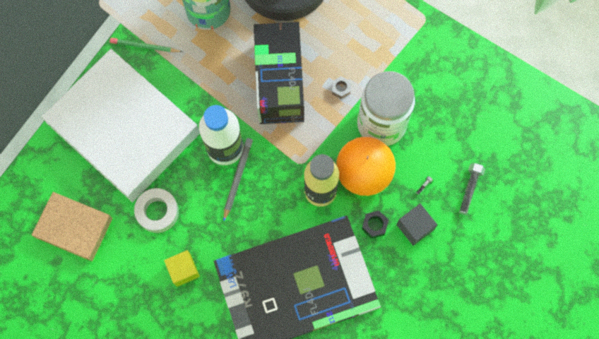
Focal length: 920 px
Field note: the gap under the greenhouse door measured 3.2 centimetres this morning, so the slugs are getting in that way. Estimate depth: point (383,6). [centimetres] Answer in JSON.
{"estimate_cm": 133.5}
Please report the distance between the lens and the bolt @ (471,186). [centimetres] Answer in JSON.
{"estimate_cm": 124.9}
